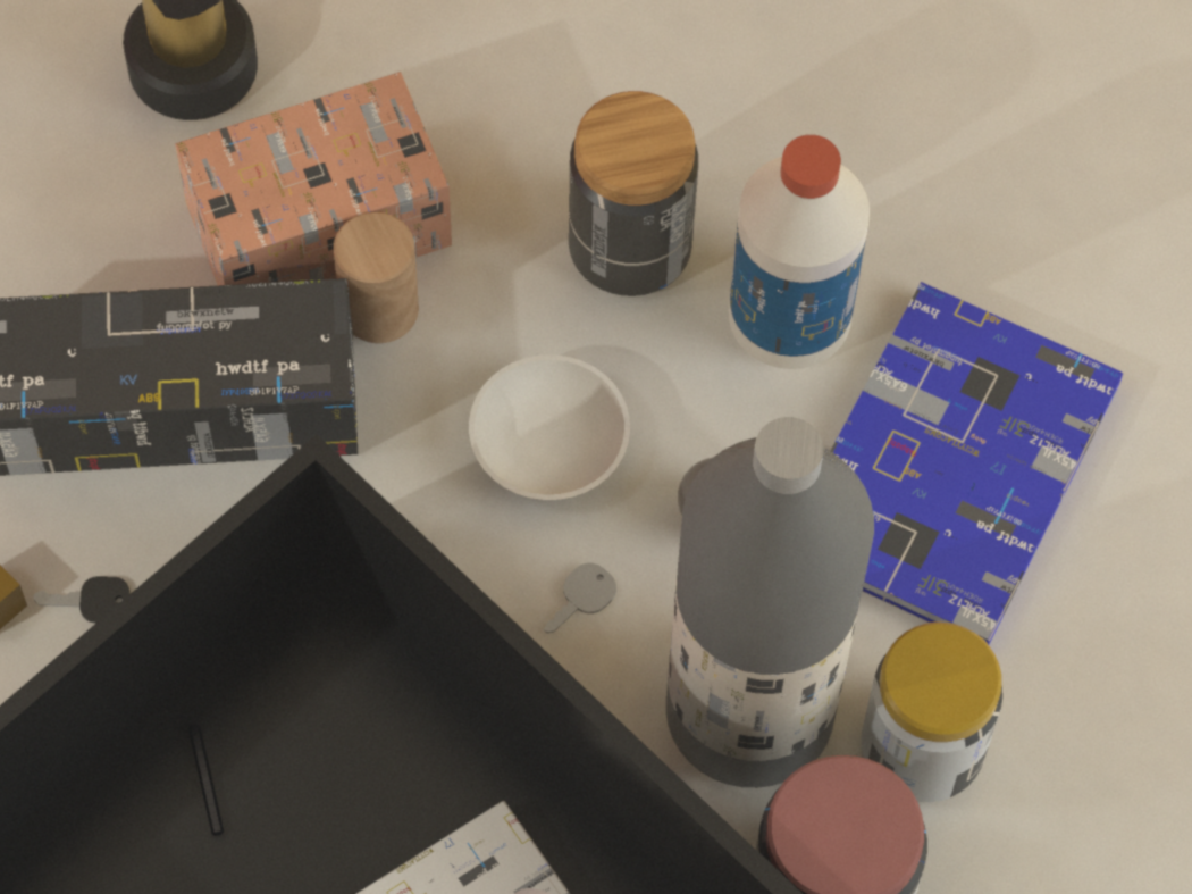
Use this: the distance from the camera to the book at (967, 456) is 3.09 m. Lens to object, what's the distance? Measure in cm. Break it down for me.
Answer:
Distance ≈ 309.0 cm (as stated)
No estimate is needed, so the answer is 309.0 cm.
